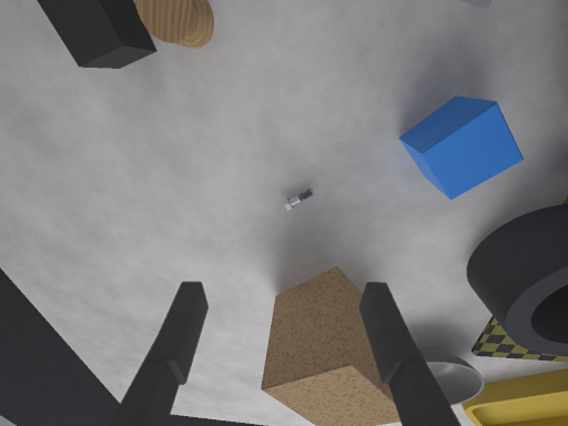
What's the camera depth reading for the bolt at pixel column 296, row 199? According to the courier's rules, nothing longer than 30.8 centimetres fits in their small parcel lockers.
18 centimetres from the camera.
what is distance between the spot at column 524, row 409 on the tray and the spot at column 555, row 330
Close to 25.1 centimetres.
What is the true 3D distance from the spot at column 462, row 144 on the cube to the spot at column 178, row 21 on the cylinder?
Straight line: 15.6 centimetres.
